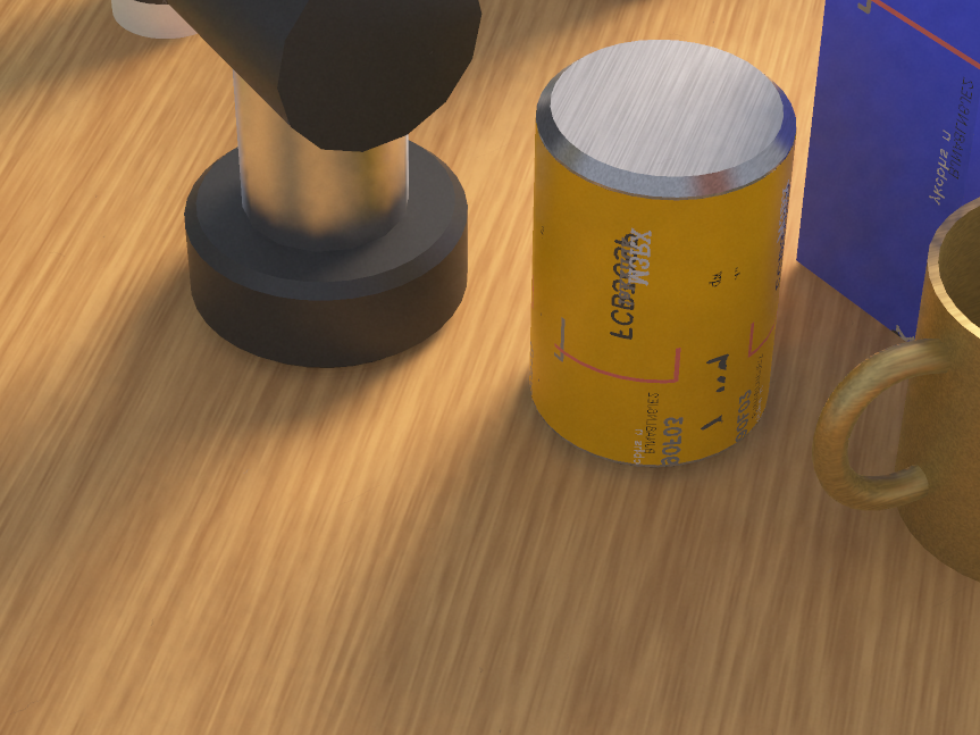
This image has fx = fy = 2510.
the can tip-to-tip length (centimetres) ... 12.6
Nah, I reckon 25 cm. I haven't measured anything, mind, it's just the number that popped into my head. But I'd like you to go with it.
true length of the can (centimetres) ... 12.6
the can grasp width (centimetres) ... 7.2
